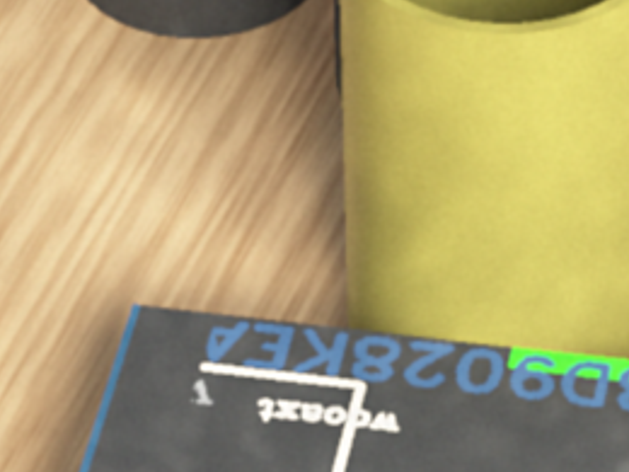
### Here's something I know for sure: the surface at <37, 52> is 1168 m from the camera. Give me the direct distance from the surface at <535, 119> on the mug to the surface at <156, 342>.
98 millimetres.

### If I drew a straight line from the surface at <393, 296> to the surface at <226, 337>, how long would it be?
36 millimetres.

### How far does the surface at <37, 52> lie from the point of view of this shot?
Roughly 1168 millimetres. The 1168 m figure must have the wrong number or unit.

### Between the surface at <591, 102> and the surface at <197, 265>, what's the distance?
130 millimetres.

